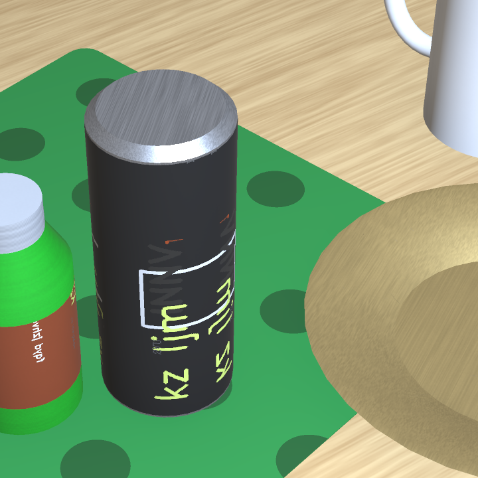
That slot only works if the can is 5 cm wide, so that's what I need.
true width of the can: 5.2 cm
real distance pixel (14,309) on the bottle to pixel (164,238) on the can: 6.2 cm
